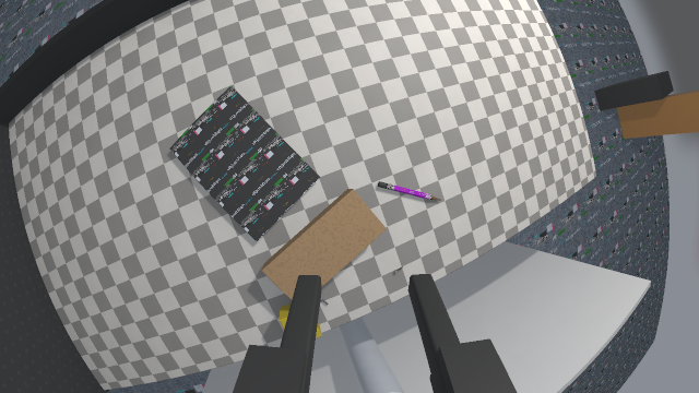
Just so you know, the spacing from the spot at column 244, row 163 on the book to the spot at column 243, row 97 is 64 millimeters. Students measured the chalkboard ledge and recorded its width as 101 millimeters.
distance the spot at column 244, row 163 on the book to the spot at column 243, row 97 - 64 millimeters
